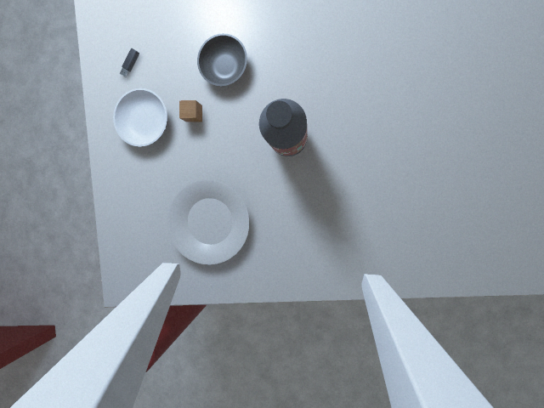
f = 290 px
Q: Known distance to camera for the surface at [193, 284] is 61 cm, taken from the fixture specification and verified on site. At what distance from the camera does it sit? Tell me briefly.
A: Relative to the camera, the surface at [193, 284] sits at a depth of 61 cm.
